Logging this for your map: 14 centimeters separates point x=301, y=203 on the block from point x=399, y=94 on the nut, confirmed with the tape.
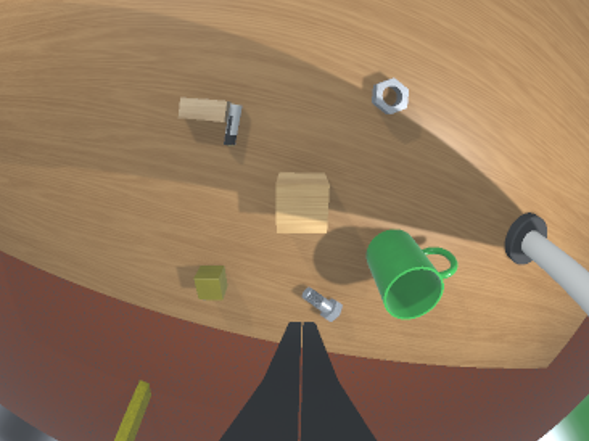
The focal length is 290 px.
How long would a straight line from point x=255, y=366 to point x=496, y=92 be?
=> 119.1 centimeters
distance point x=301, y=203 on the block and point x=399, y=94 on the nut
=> 14 centimeters
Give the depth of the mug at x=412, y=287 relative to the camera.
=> 29 centimeters
